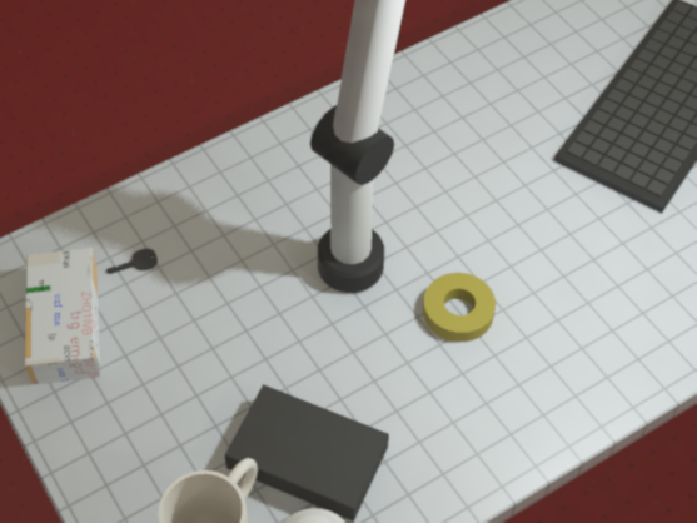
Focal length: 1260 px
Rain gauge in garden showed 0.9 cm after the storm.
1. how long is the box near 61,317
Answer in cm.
About 13.5 cm.
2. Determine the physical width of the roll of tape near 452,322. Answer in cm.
Approximately 7.1 cm.
